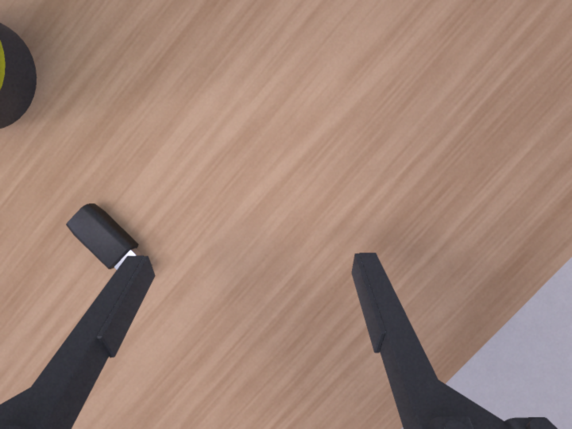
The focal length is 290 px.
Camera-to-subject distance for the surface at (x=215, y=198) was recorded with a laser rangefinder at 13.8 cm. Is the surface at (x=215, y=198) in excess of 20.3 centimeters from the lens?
Nope.
